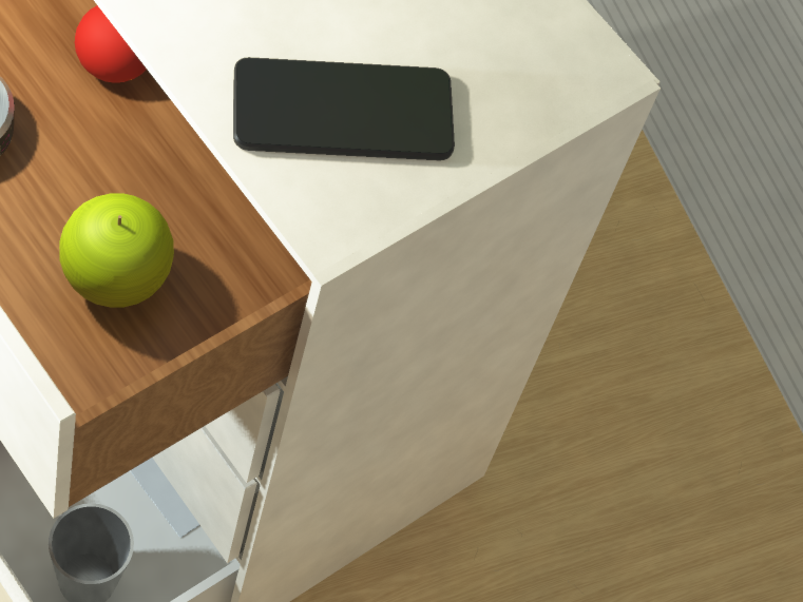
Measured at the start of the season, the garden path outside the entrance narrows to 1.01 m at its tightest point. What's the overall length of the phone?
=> 0.15 m.
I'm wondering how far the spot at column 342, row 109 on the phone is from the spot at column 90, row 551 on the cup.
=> 0.69 m.
